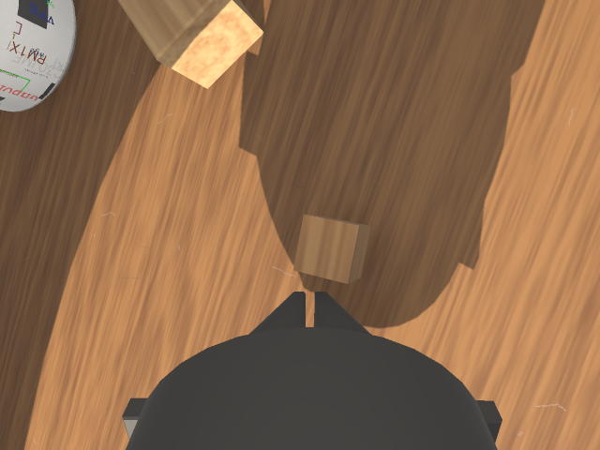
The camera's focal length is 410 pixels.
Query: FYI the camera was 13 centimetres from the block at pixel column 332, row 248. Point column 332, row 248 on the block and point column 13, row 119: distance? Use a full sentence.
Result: The direct distance between point column 332, row 248 on the block and point column 13, row 119 works out to 18.8 centimetres.
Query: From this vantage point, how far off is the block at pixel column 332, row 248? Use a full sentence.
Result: Seen from the camera, the block at pixel column 332, row 248 lies at a depth of 13 centimetres.
